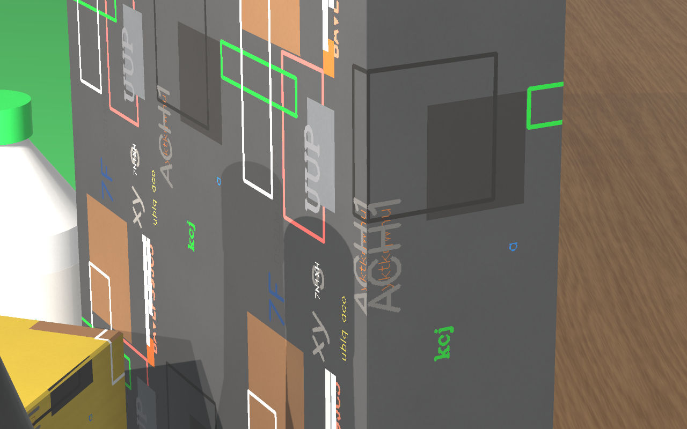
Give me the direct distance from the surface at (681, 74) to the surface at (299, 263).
Around 362.2 cm, point to point.
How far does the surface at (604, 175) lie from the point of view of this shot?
Roughly 344.4 cm from the viewpoint.
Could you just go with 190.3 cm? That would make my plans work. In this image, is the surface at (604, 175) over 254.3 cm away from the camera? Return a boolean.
True
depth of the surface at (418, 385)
About 50.4 cm from the camera.
